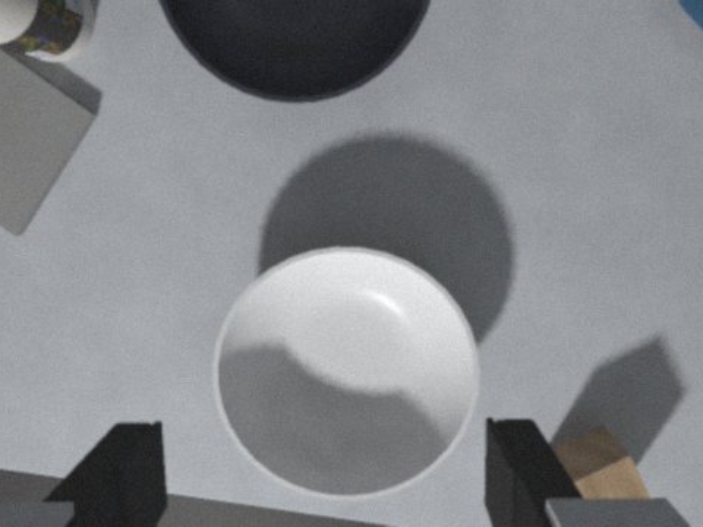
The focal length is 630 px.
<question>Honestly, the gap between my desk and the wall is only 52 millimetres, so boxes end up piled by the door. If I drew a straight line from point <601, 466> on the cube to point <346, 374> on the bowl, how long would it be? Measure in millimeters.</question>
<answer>around 153 millimetres</answer>
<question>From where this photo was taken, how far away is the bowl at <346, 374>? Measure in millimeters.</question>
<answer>around 382 millimetres</answer>
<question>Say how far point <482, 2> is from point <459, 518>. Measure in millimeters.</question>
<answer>around 312 millimetres</answer>
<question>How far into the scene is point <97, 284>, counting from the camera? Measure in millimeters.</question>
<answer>around 378 millimetres</answer>
